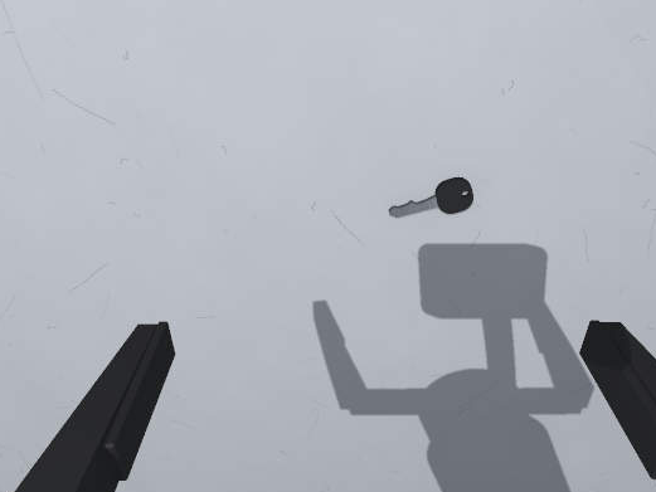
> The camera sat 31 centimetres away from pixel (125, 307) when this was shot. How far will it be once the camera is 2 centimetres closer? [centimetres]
29 centimetres
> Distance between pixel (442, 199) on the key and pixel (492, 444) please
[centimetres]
~21.7 centimetres
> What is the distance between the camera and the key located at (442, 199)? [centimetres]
~26.5 centimetres
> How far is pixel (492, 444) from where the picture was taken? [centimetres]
~37.8 centimetres
